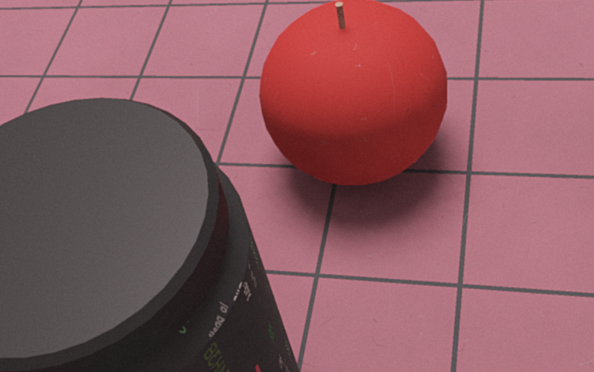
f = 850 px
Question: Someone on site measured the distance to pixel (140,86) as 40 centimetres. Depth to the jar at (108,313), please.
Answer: Roughly 17.6 centimetres.

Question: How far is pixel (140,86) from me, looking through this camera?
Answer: 40 centimetres.

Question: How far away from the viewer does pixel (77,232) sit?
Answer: Roughly 19.2 centimetres.

